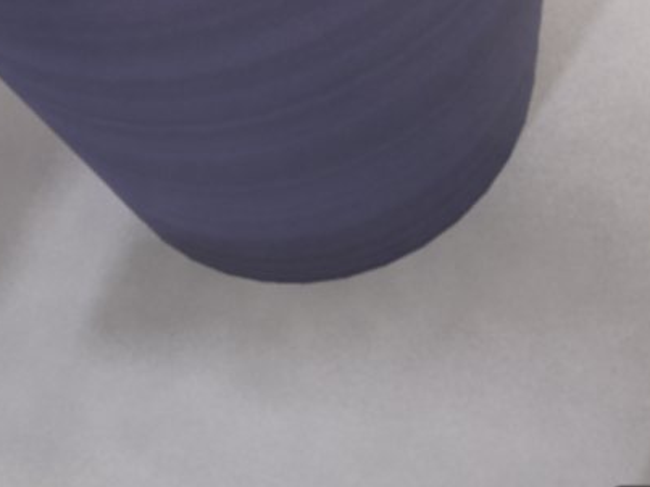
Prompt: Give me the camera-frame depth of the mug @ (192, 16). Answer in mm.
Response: Estimated at 75mm.

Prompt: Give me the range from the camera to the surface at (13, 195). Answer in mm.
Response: 161mm.

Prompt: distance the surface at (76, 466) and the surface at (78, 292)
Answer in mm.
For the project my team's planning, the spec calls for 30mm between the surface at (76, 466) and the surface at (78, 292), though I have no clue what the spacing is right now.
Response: Somewhere around 29mm.

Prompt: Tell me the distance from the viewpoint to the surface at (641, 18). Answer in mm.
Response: Its depth is about 153mm.

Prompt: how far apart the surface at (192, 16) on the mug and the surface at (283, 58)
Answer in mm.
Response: Roughly 11mm in a straight line.

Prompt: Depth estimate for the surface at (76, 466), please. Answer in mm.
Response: It's roughly 144mm from the lens.

